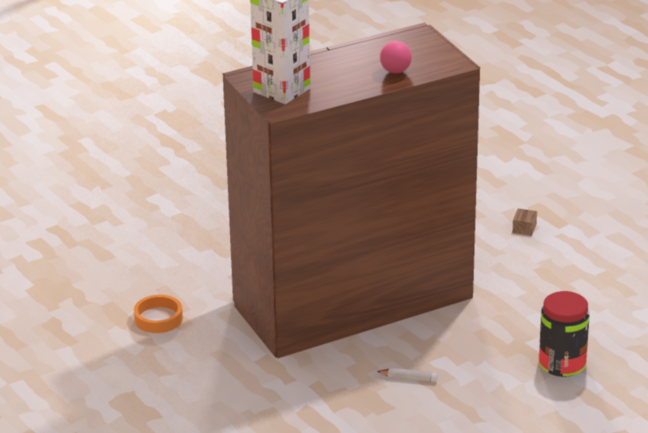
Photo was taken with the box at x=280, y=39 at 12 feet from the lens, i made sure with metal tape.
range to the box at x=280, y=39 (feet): 12
